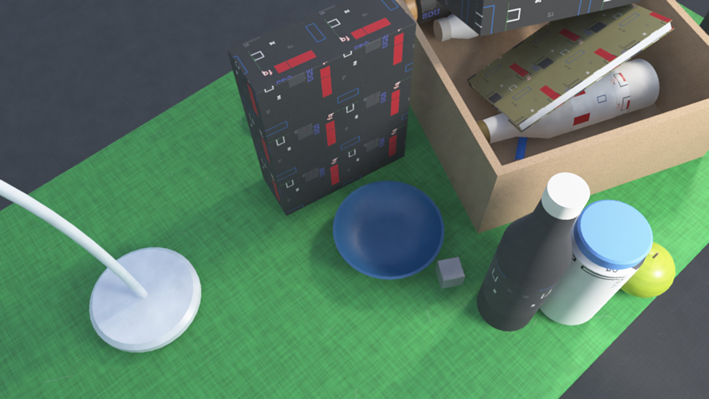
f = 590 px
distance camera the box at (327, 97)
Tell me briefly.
Depth: 0.556 m.
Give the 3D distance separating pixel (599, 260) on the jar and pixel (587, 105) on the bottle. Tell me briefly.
~0.262 m
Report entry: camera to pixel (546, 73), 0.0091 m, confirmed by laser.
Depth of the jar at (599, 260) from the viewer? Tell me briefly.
Maybe 0.49 m.
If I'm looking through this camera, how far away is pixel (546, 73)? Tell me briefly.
Roughly 0.686 m. The 0.0091 m figure must have the wrong number or unit.
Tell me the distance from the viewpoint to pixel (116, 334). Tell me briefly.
I'd estimate 0.6 m.
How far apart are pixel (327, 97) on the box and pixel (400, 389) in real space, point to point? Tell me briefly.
I get 0.293 m.
